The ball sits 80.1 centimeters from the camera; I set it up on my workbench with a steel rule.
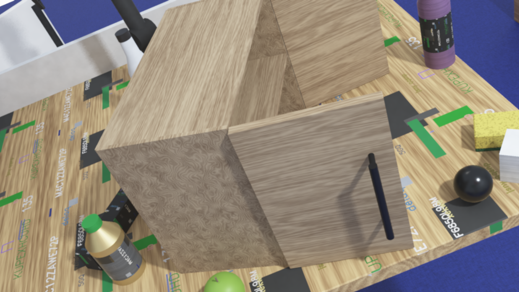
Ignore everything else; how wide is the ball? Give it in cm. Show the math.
Distance from the camera ≈ 80.1 cm (given)
Edges: (453, 183), (492, 183)
Size in pixels = 492 - 453 = 39 px
Focal length ≈ 540 px
Real size = distance from the camera × size in pixels / focal length = 80.1 × 39 / 540 = 5.8 cm
